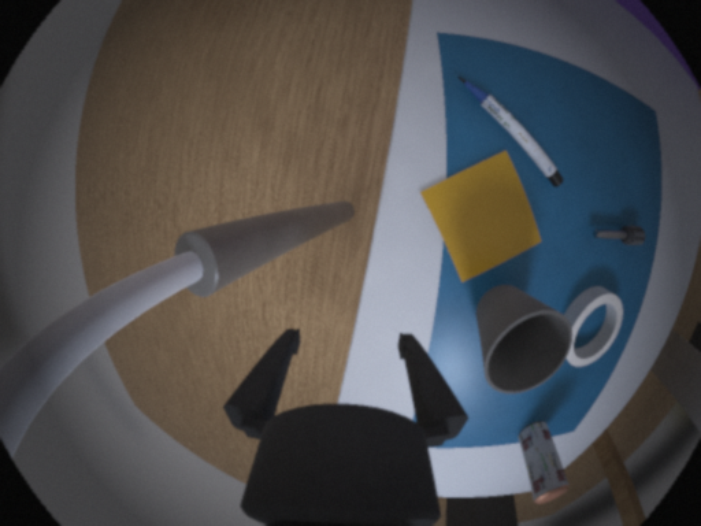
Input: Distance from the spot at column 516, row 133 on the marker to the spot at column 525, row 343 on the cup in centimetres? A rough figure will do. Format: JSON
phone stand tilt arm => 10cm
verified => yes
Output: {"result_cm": 20}
